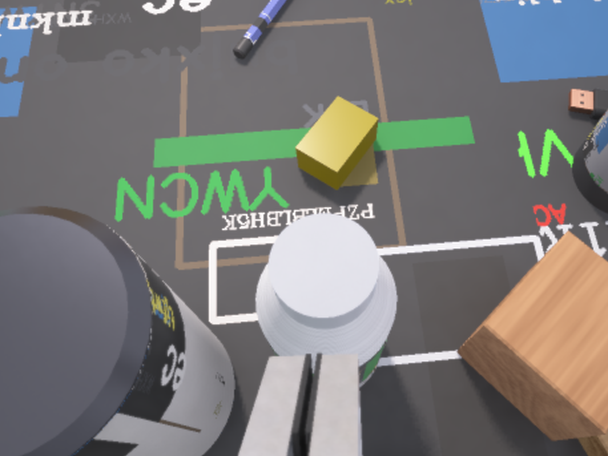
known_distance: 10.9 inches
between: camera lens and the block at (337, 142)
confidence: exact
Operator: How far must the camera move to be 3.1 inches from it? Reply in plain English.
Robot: Going by the figure you gave, it's 7.8 inches.
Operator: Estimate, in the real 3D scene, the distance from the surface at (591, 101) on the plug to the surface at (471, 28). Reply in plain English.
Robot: It comes to 3.3 inches.
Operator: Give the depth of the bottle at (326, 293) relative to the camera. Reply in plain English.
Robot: Depth: 5.9 inches.
